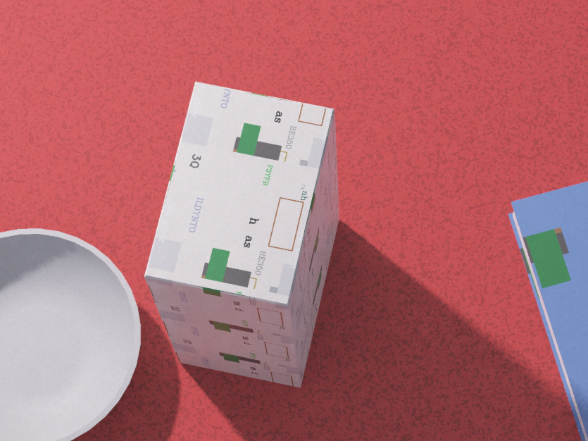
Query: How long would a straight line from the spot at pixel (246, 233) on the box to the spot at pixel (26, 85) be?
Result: 25.3 cm.
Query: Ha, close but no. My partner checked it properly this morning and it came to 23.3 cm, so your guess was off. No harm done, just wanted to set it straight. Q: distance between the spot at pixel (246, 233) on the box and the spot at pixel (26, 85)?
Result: 23.3 cm.
